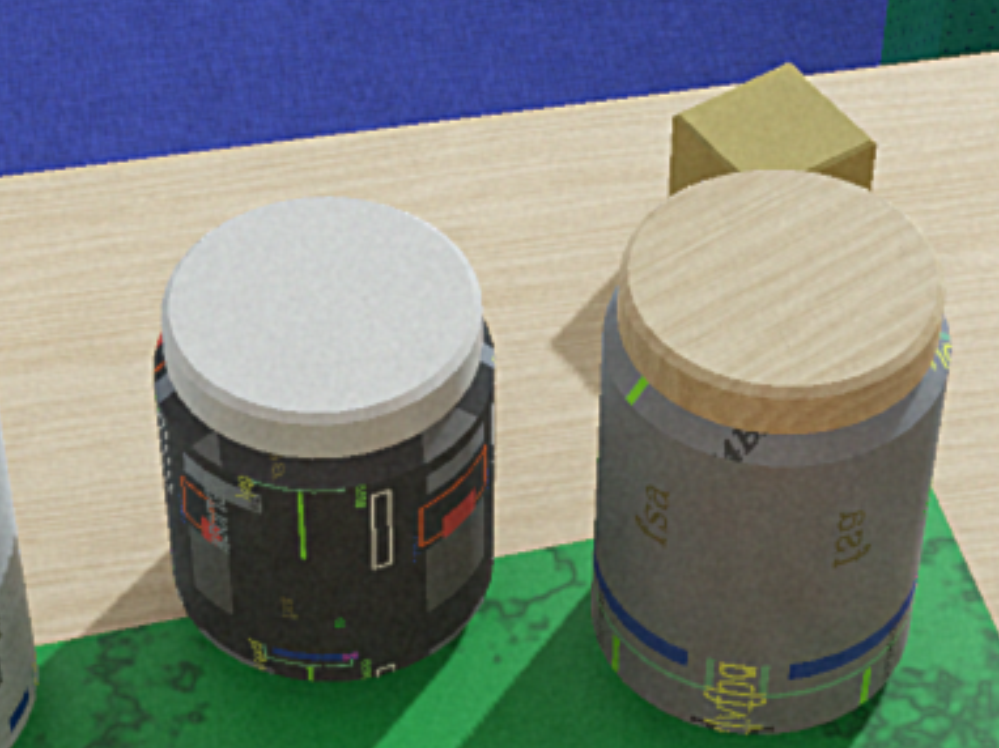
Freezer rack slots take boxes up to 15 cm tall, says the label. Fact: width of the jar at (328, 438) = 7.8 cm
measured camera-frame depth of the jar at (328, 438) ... 77.3 cm
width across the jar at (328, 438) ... 7.8 cm
